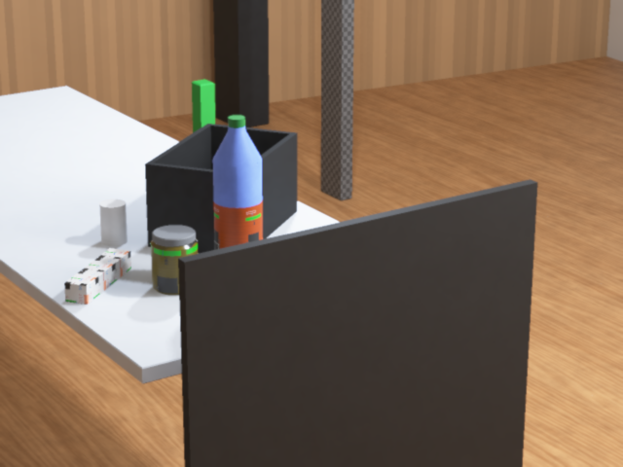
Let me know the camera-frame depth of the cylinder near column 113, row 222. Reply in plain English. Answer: 302 cm or so.
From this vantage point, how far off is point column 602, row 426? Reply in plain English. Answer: Estimated at 376 cm.
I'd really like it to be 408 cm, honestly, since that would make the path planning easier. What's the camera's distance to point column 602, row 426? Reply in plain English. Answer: Roughly 376 cm.
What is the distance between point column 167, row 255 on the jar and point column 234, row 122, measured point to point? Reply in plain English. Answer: Looks like 27 cm.
